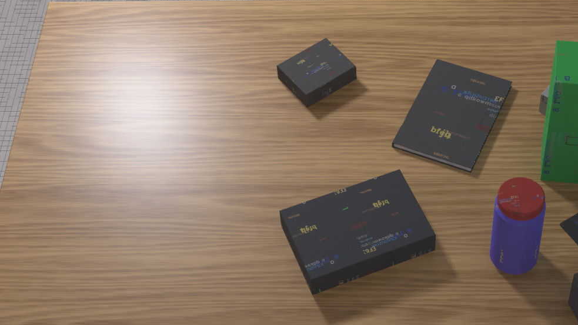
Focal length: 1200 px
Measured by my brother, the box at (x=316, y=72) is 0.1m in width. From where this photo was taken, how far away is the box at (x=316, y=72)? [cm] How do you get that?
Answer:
Physical size = 10.0 cm (given)
Edge pixels: (289, 88), (344, 56)
Size in pixels = sqrt((344 - 289)^2 + (88 - 56)^2) = 64 px
Depth = focal length * physical size / size in pixels = 1200 * 10.0 / 64 = 187.5 cm
